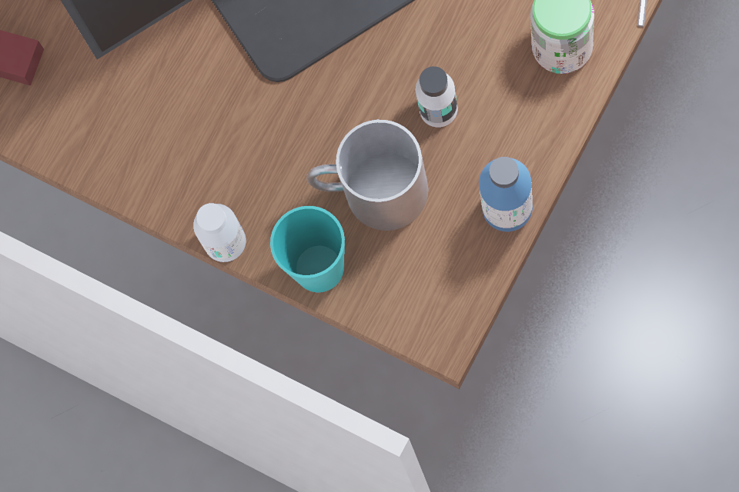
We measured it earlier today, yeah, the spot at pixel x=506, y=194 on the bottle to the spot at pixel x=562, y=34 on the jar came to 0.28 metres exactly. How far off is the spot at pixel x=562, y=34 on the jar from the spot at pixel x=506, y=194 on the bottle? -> 0.28 metres
